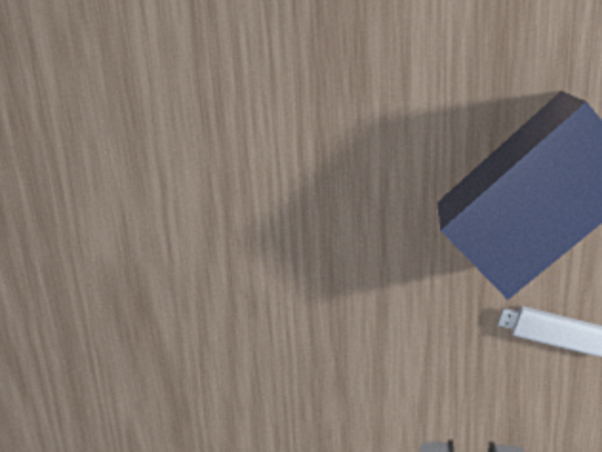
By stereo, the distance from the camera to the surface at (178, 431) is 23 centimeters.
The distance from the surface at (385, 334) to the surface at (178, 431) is 8.3 centimeters.
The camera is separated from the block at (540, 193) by 15.5 centimeters.
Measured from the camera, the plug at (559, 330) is 18.9 centimeters away.
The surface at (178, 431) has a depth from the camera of 23 centimeters.
